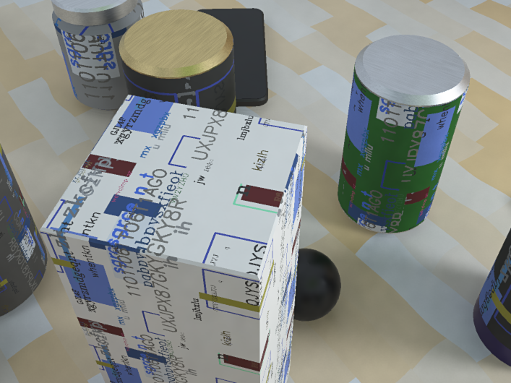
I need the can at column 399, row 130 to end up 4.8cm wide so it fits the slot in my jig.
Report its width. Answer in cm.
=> 6.3cm
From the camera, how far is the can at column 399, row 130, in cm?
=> 34.2cm
